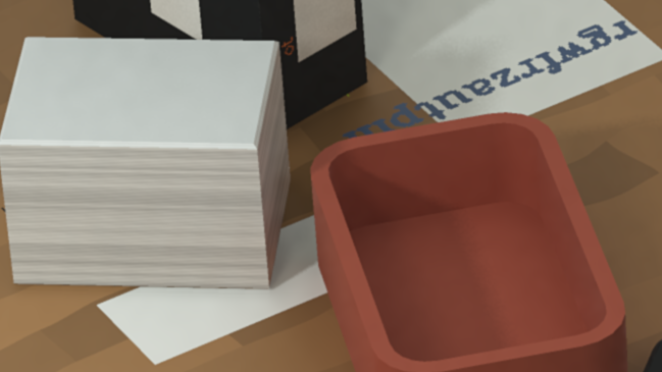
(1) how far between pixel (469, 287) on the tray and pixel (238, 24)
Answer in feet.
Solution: 0.4 ft
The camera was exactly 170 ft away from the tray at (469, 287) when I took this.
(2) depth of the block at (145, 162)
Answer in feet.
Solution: 5.7 ft
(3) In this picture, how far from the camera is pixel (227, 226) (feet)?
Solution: 5.7 ft
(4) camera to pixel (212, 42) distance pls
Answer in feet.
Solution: 5.8 ft
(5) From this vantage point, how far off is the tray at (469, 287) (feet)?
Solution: 170 ft can't be right. It looks like about 5.7 ft.
